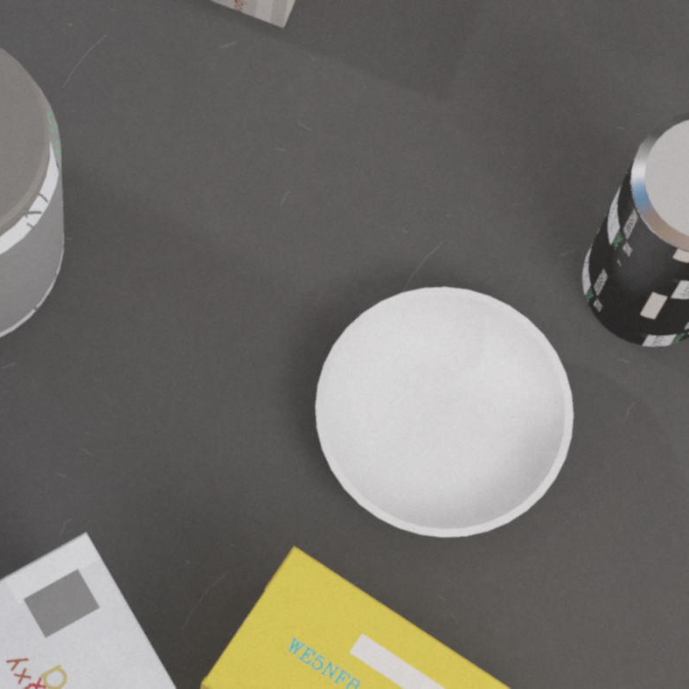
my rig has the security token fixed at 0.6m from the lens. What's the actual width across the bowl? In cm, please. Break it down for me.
Depth ≈ 128.0 cm
Endpoints: (329, 354), (559, 469)
Apparent size = √((559 - 329)² + (469 - 354)²) = 257 px
Focal length ≈ 3380 px
Real size = depth × apparent size / focal length = 128.0 × 257 / 3380 = 9.7 cm
